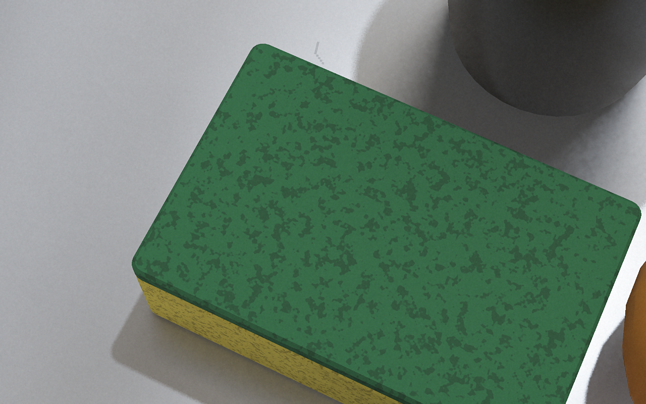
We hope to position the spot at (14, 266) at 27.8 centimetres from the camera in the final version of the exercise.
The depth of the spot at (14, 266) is 33.3 centimetres.
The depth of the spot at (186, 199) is 30 centimetres.
